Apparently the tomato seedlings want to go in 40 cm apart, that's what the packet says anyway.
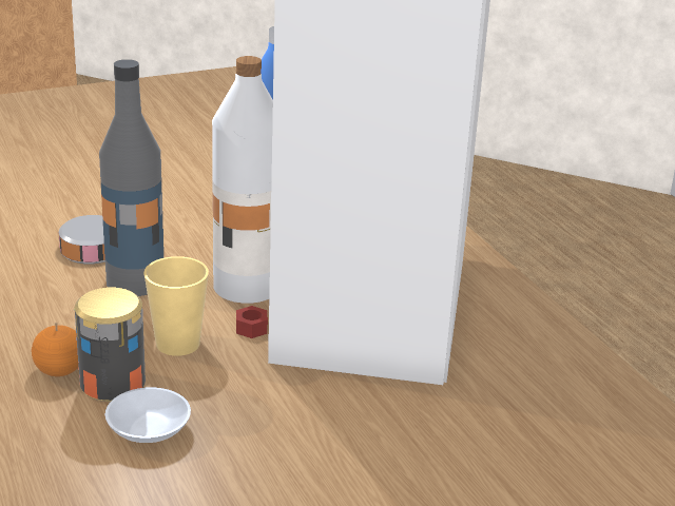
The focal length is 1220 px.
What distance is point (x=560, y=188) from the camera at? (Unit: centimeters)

379

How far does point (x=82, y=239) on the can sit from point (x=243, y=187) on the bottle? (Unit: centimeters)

27

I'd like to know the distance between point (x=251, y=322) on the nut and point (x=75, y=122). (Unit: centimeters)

73

